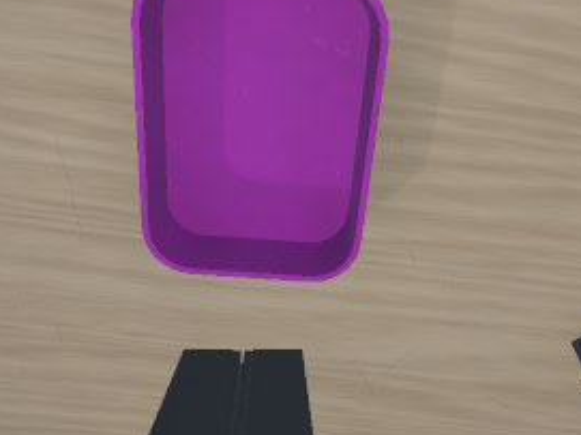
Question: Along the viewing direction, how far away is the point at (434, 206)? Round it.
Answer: I'd estimate 26 centimetres.

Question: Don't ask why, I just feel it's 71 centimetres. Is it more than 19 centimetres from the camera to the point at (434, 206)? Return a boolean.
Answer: true

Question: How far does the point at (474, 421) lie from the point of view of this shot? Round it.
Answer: The camera is 31 centimetres from the point at (474, 421).

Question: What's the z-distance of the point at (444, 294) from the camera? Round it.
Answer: Roughly 27 centimetres.

